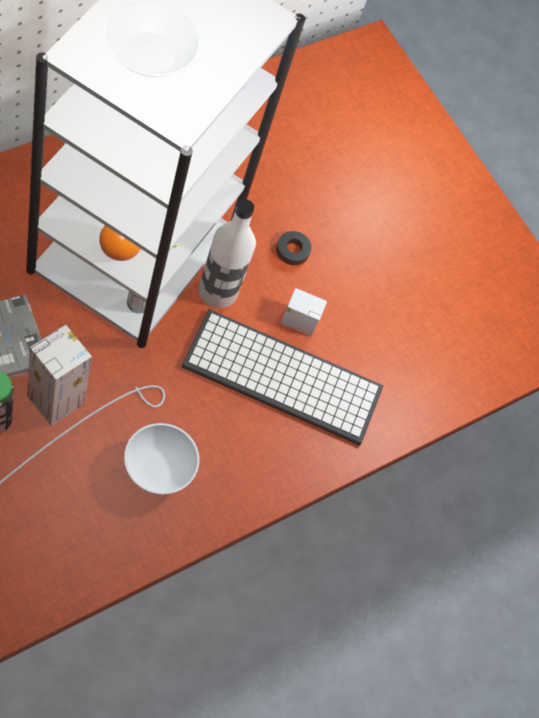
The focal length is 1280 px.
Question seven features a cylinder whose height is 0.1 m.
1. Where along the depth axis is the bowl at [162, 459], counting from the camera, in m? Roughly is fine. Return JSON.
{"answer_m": 2.3}
